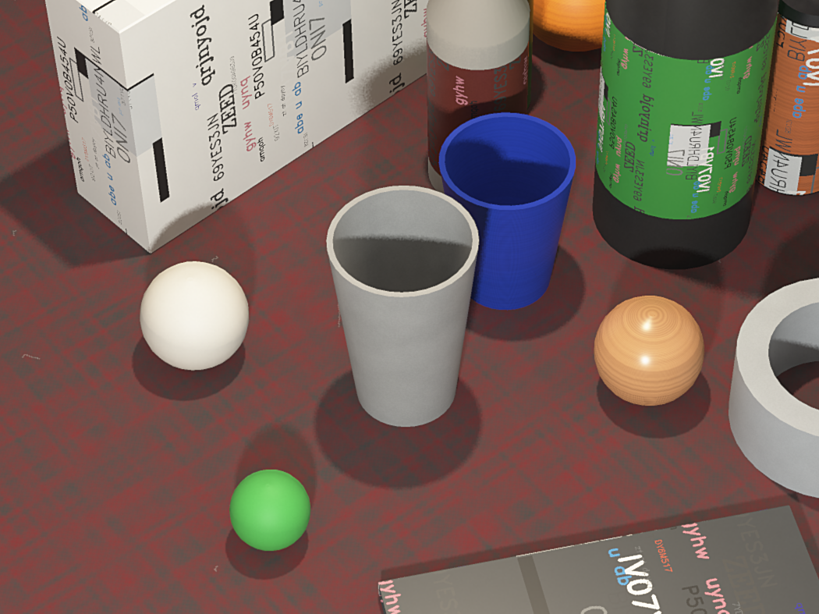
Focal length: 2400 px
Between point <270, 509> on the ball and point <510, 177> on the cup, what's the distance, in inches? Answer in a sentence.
The vector from point <270, 509> on the ball to point <510, 177> on the cup has a length of 9.6 inches.
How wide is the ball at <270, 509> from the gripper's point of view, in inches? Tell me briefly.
For the ball at <270, 509>, the width is 1.5 inches.
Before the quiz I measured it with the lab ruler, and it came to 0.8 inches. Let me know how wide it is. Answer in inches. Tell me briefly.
The true width of the ball at <270, 509> is 0.8 inches.
